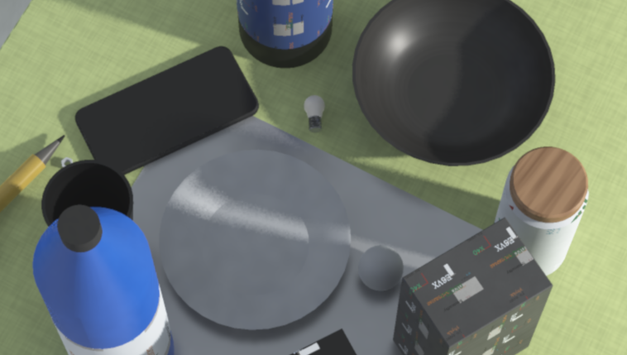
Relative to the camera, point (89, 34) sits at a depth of 161 cm.
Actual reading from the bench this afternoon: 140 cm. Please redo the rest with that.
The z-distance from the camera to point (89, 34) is 140 cm.
